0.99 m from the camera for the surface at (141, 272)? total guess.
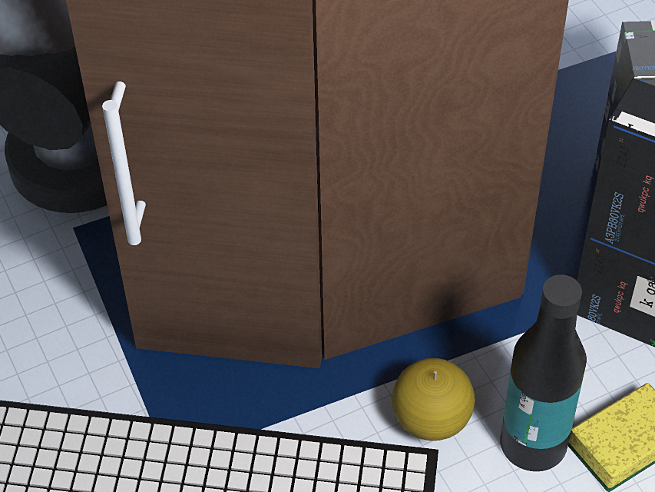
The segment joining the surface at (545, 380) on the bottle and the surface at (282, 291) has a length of 0.24 m.
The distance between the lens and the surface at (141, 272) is 1.32 m.
